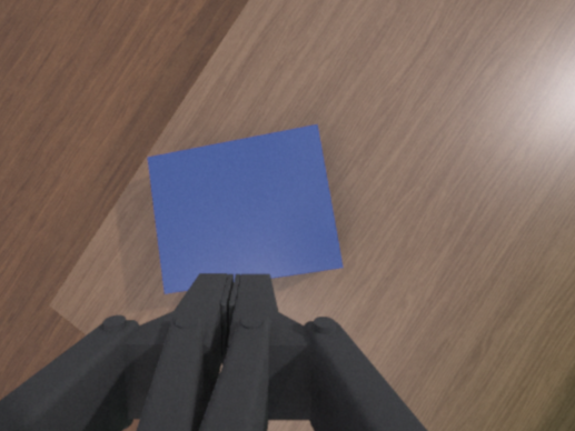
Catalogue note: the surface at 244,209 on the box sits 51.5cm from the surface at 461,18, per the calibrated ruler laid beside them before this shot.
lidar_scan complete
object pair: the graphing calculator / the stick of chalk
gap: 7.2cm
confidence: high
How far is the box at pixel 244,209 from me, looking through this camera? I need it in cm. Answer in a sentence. That's 57cm.
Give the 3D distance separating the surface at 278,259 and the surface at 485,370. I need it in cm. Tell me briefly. 38.8cm
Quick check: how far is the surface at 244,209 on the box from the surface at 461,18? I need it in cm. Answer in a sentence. It comes to 51.5cm.
